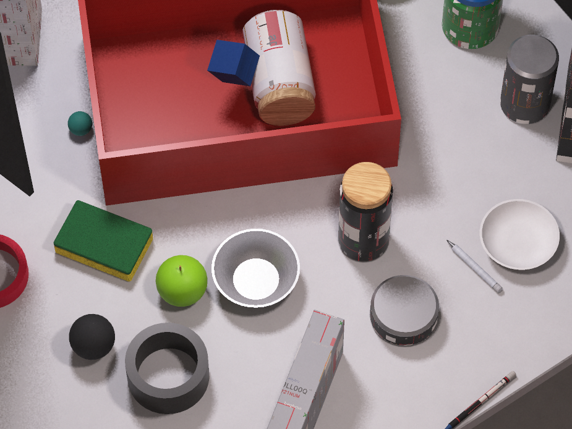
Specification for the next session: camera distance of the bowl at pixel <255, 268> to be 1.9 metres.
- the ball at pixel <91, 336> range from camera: 2.8 metres
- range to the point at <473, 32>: 3 metres
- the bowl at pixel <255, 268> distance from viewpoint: 2.9 metres
